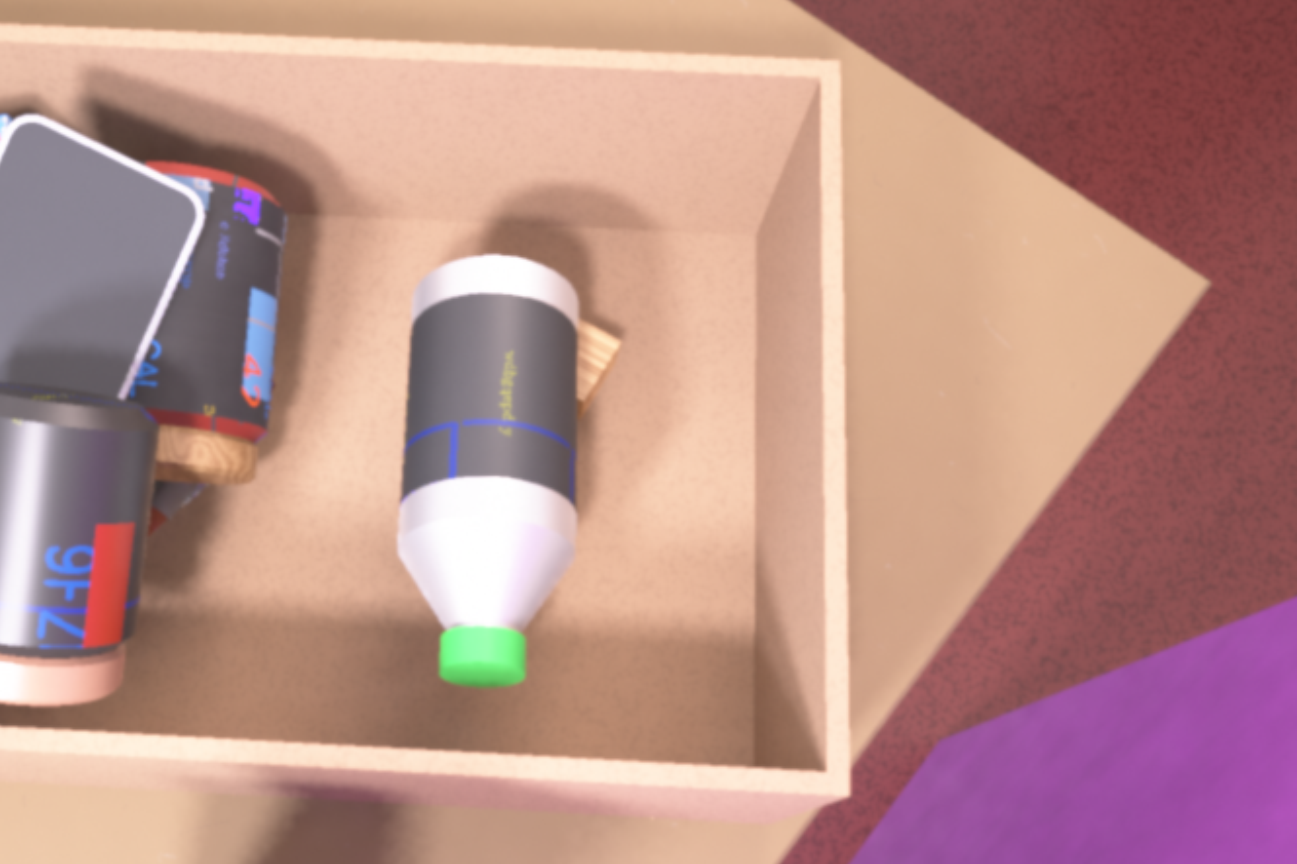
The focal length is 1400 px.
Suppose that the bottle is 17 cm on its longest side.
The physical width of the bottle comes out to 7 cm.
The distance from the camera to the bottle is 52 cm.
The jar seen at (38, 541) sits 46 cm from the camera.
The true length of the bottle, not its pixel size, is 17 cm.
